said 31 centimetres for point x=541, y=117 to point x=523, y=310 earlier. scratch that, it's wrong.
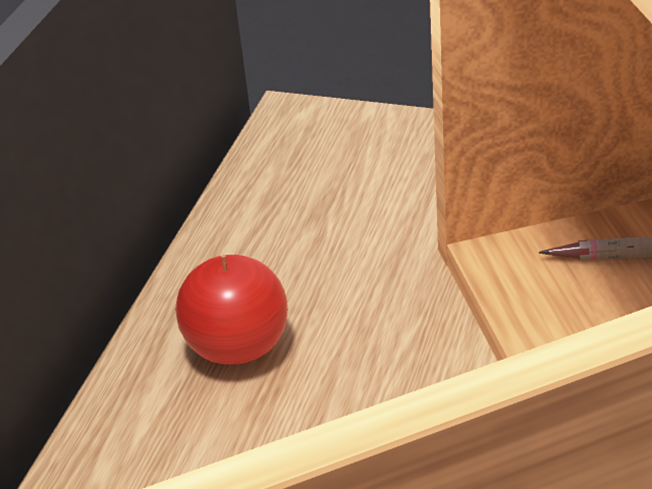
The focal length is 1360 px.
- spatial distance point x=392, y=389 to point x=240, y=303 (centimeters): 9.9
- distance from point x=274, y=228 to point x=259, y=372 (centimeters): 13.3
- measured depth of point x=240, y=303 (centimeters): 75.5
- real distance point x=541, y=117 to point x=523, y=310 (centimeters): 11.3
